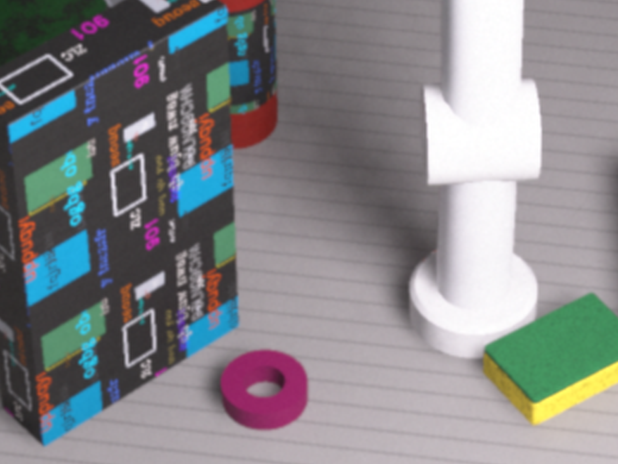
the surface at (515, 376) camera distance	2.31 m
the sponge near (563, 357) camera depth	2.33 m
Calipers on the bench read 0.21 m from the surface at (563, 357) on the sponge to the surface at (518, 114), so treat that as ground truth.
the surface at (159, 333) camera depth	2.33 m
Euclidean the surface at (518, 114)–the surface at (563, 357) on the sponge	0.21 m
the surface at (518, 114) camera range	2.23 m
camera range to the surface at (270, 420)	2.31 m
